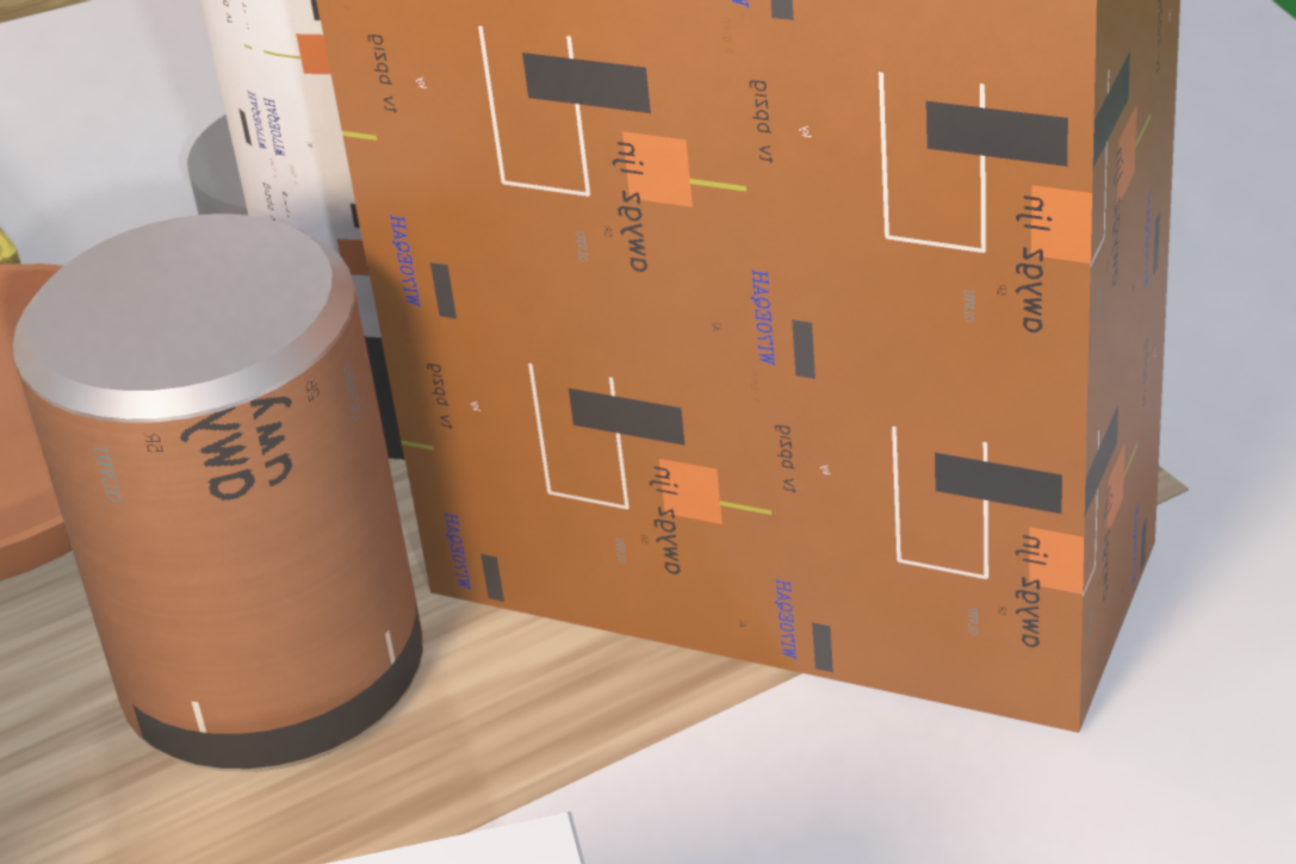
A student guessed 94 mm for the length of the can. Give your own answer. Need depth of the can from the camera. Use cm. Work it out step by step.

Real size ≈ 12.6 cm
Endpoints: (153, 223), (317, 757)
Apparent size = √((317 − 153)² + (757 − 223)²) = 559 px
Focal length ≈ 2520 px
Distance from the camera = focal length × real size ÷ apparent size = 2520 × 12.6 ÷ 559 = 56.8 cm
